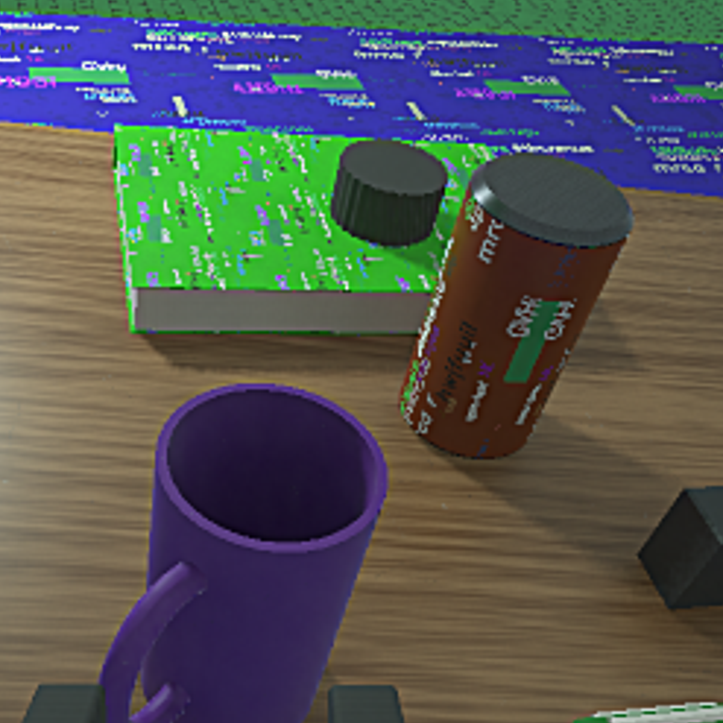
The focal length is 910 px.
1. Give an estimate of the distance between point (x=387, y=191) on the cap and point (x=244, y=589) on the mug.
Approximately 11.7 inches
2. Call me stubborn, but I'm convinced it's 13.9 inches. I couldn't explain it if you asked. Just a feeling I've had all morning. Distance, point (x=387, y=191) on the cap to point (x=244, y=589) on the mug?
Approximately 11.7 inches
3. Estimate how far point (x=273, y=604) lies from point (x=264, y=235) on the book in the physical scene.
Approximately 11.4 inches
